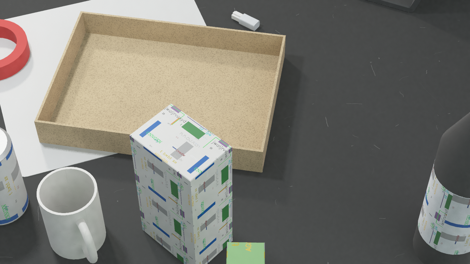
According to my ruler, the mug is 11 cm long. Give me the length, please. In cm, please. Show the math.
Actual size = 11.0 cm (given)
No estimate is needed, so the answer is 11.0 cm.
